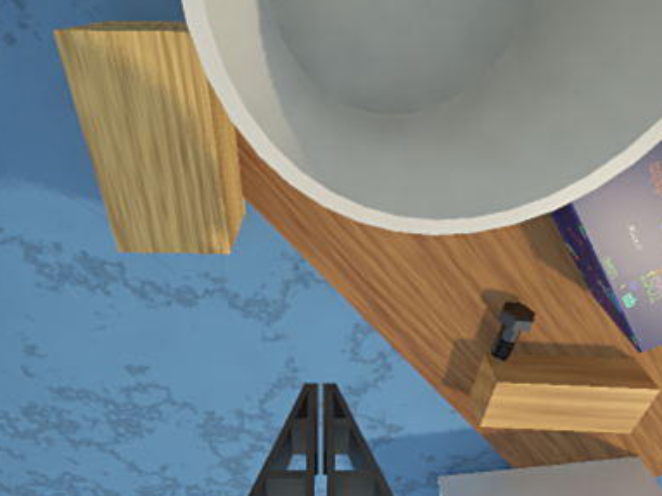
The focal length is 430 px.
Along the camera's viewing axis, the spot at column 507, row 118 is 10.5cm out.
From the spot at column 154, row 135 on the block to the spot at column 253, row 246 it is 6.4cm.
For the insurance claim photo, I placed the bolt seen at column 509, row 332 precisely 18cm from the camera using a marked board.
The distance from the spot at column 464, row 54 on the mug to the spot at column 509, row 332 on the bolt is 11.1cm.
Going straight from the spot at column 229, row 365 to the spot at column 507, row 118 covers 16.4cm.
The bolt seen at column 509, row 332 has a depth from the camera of 18cm.
